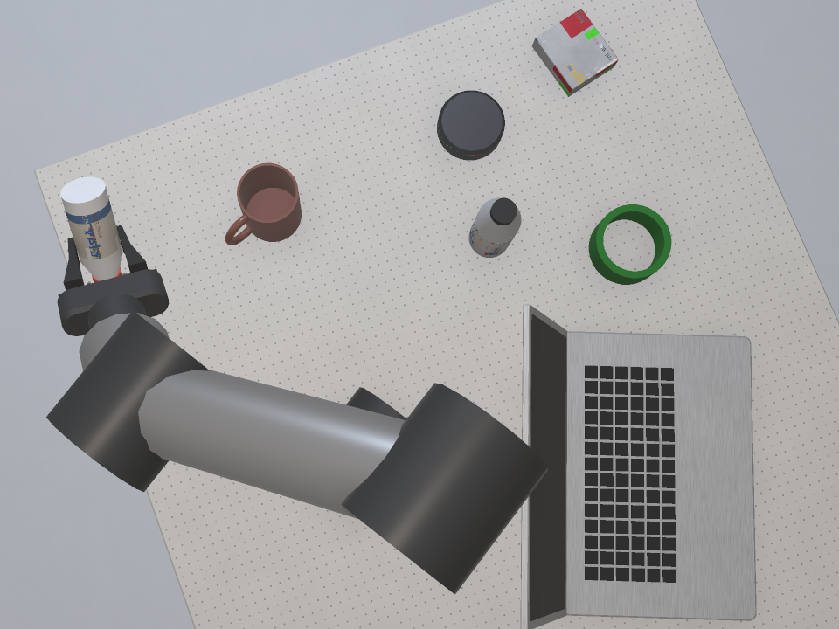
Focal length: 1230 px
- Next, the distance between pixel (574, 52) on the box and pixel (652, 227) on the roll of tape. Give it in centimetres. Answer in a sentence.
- My estimate is 24.6 cm.
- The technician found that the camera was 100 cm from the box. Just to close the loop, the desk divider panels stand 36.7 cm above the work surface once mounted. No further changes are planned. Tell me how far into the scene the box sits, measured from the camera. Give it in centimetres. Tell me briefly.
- 100 cm from the camera.
